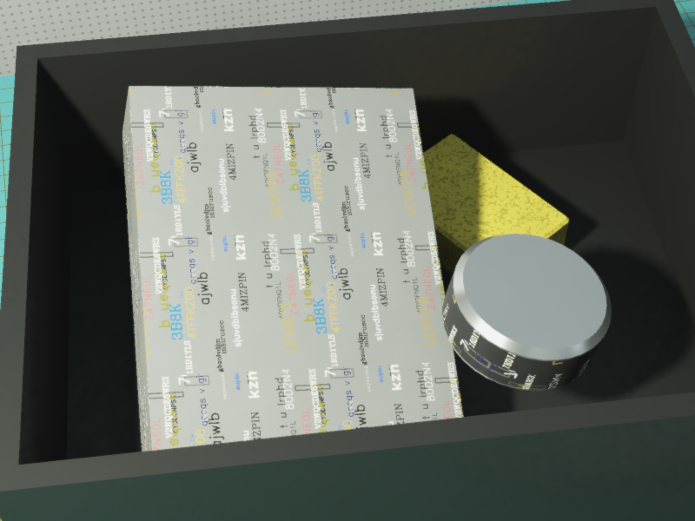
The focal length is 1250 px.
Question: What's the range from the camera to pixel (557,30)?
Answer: 77.3 centimetres.

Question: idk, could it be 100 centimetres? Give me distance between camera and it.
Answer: 77.3 centimetres.

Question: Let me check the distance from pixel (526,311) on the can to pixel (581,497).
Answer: 9.8 centimetres.

